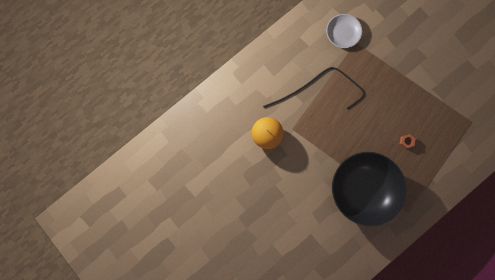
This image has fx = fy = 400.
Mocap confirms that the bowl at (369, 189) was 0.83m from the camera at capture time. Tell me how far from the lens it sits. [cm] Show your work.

Depth = 83.0 cm (from the question)
There's nothing to calculate: the depth is 83.0 cm.
